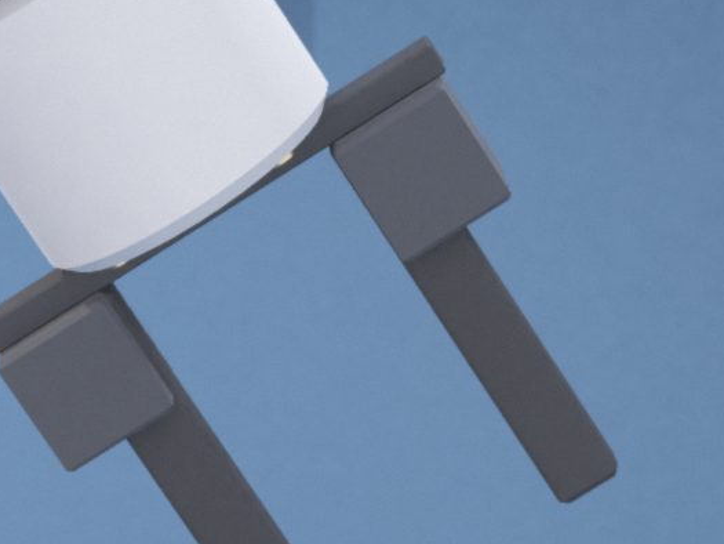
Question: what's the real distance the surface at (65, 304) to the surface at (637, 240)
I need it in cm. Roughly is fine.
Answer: 36 cm

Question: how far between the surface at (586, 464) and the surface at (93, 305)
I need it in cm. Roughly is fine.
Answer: 10 cm

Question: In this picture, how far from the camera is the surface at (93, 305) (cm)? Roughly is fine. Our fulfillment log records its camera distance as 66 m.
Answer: It looks closer to 66 cm, so I'd double-check that 66 m.

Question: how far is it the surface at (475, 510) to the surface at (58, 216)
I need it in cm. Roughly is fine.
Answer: 31 cm

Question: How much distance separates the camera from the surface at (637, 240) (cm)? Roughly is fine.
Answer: 100 cm

